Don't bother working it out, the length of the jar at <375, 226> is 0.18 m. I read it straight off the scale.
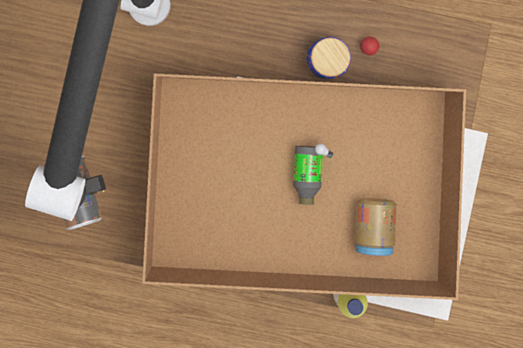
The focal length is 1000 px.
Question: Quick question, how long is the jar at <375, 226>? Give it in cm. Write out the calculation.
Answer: True span ≈ 18.0 cm (your figure)
So the length is 18.0 cm.
